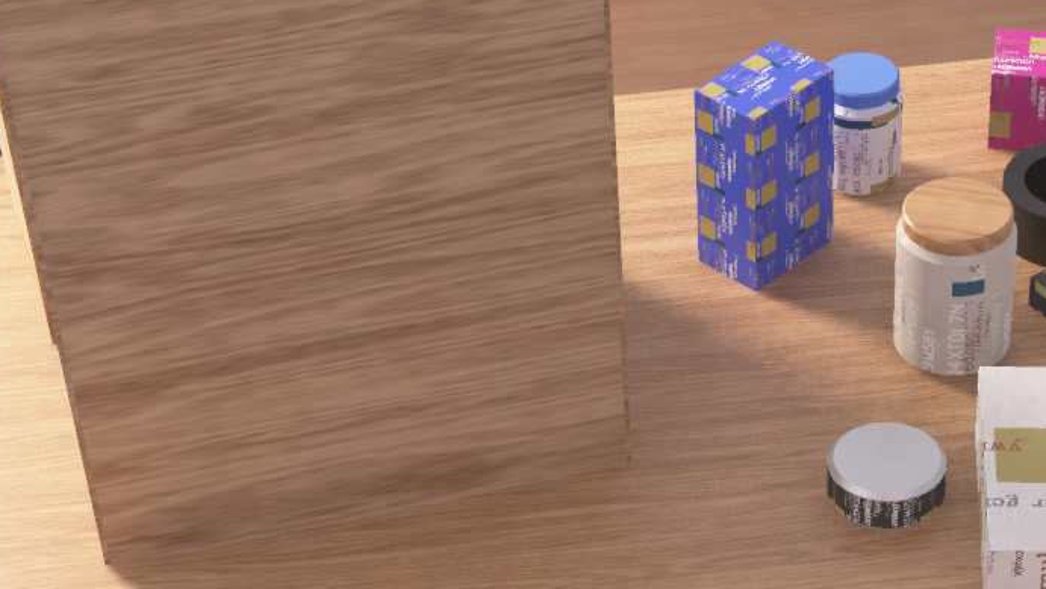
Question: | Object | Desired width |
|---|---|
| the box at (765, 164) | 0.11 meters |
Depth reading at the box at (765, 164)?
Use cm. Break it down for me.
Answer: Actual span: about 11.0 cm
Edge pixels: (697, 166), (833, 166)
Span in the image = 833 - 697 = 136 px
Focal length: about 2850 px
Distance = focal length * actual span / span in the image = 2850 * 11.0 / 136 = 230.5 cm
